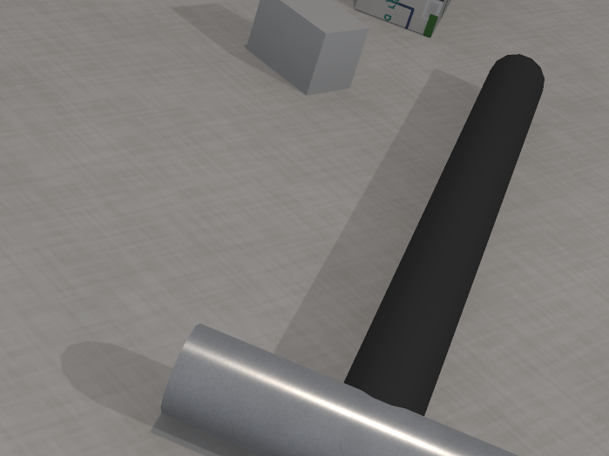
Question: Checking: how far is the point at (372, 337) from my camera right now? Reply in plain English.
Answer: Looks like 41.7 centimeters.

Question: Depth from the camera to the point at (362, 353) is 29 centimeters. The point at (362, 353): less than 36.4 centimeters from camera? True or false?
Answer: True.

